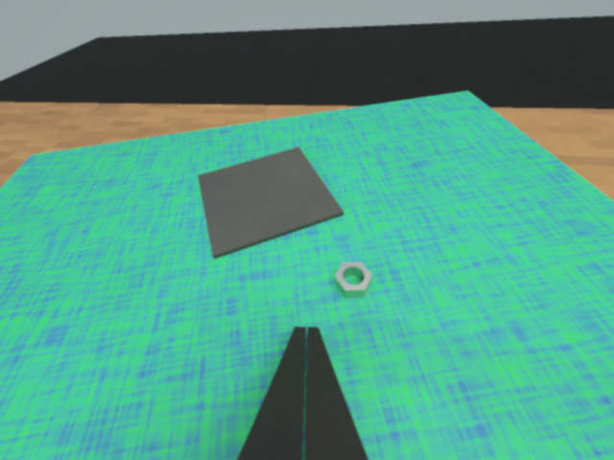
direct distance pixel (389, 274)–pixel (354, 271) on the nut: 1.9 centimeters
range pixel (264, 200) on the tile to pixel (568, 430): 17.5 centimeters
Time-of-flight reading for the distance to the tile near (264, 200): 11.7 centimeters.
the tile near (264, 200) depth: 11.7 centimeters
